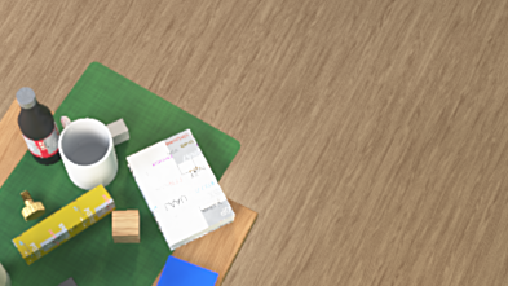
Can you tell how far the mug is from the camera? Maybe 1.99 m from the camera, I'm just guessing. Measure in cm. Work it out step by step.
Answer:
True span ≈ 9.2 cm
Opposite edges: (62, 156), (111, 144)
Span in the image = sqrt((111 - 62)^2 + (156 - 144)^2) = 50 px
Focal length ≈ 960 px
Depth = focal length * true span / span in the image = 960 * 9.2 / 50 = 176.6 cm
